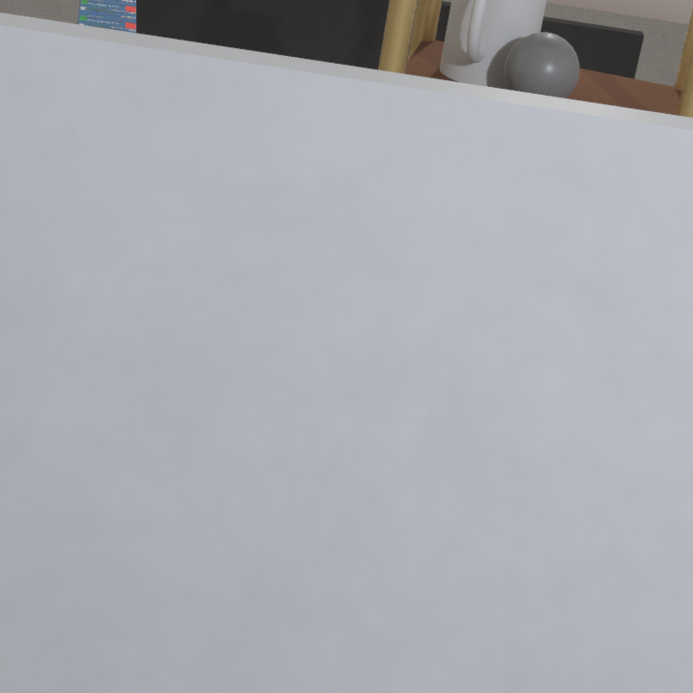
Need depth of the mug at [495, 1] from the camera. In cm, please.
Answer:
142.8 cm or so.
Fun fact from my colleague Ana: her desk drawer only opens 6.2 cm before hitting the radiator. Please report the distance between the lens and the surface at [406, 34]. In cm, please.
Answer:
Looks like 137.5 cm.
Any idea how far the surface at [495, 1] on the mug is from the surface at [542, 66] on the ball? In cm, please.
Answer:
The distance is about 7.4 cm.
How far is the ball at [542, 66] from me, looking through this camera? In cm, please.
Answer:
Its depth is about 139 cm.
